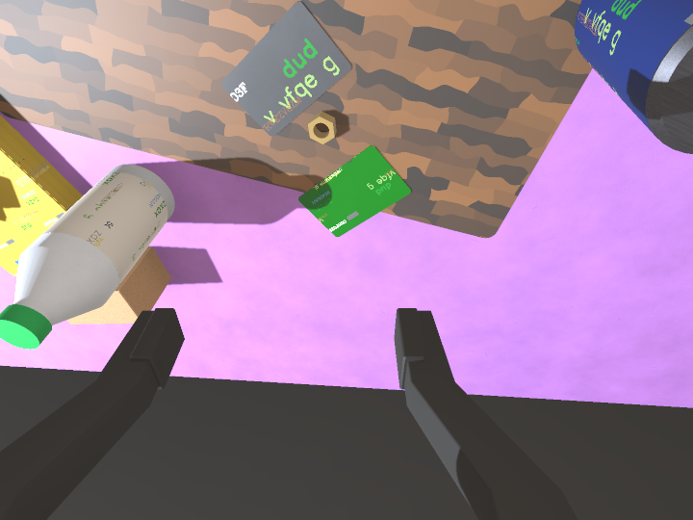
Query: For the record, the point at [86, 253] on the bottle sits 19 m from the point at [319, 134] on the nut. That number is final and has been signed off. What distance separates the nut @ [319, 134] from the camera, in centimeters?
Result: I'd say 32.9 cm.
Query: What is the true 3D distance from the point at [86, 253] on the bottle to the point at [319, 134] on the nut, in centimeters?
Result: I think there's been a mix-up: it looks like 19 cm, not 19 m.
